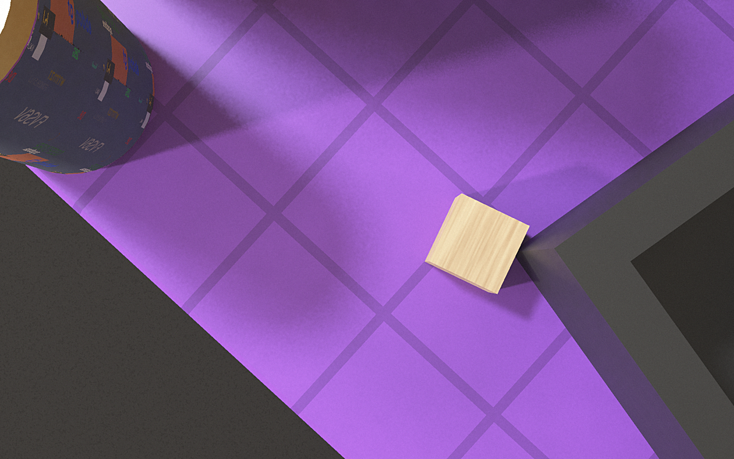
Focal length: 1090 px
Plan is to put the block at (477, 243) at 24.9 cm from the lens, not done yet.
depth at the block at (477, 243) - 32.6 cm
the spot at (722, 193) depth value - 27.4 cm
